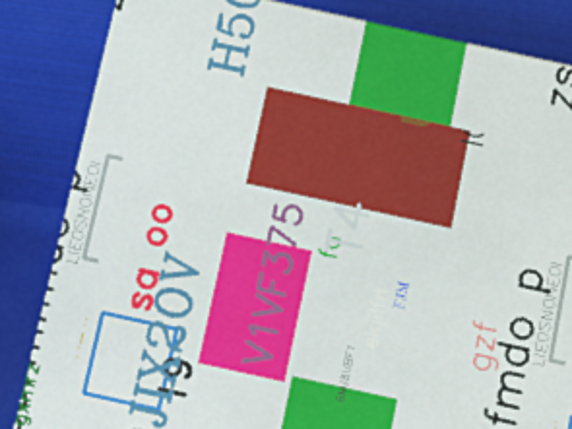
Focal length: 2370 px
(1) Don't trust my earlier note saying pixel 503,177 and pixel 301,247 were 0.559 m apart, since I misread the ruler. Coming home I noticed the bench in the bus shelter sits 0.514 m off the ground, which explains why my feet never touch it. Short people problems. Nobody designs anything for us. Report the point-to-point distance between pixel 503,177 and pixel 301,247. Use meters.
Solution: about 0.052 m
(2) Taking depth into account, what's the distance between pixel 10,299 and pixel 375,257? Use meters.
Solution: about 0.246 m
